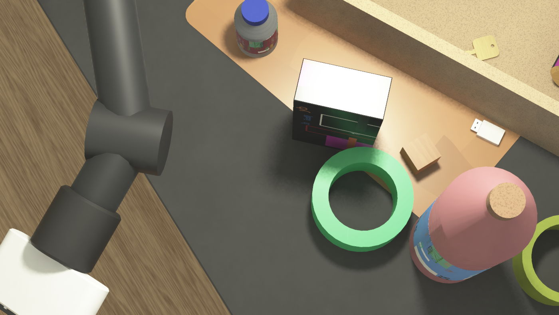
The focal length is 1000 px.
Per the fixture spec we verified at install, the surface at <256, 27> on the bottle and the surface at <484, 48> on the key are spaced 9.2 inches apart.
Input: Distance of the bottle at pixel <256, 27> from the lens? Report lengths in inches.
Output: 36.7
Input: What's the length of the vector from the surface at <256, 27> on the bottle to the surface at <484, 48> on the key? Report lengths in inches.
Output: 9.2
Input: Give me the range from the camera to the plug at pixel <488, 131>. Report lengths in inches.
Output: 38.5
